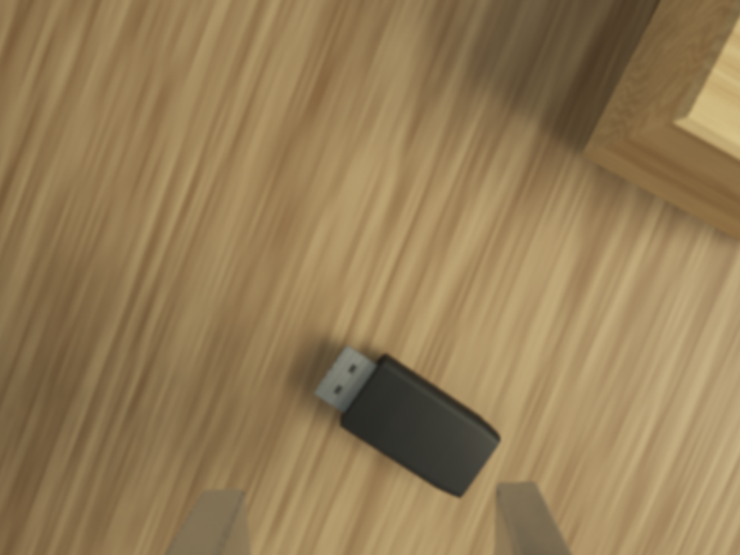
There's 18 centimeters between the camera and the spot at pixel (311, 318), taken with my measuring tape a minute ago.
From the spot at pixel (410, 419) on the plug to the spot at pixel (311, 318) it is 4 centimeters.
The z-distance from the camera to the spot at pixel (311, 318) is 18 centimeters.
